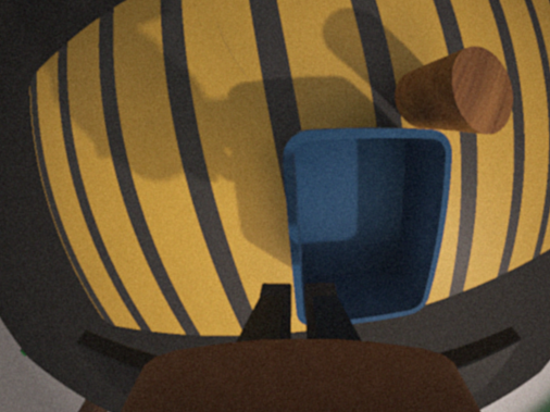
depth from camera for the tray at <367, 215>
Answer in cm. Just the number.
12.7
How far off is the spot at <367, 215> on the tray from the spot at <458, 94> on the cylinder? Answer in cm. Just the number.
8.3
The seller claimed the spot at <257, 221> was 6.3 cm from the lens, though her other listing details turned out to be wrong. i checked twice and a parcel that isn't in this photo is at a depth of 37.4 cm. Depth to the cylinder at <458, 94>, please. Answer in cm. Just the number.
5.7
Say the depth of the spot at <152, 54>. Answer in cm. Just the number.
11.1
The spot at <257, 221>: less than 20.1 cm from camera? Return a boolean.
true
